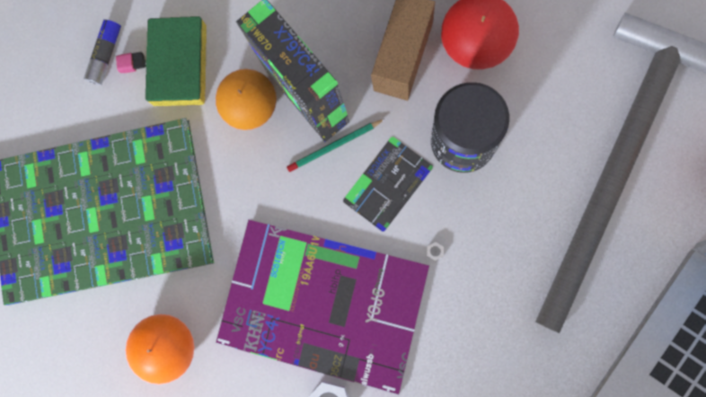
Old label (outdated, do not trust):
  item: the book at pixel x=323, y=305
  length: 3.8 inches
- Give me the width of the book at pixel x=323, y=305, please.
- 5.1 inches
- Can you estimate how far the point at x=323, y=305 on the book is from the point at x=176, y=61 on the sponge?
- 11.7 inches
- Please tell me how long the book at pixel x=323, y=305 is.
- 7.4 inches
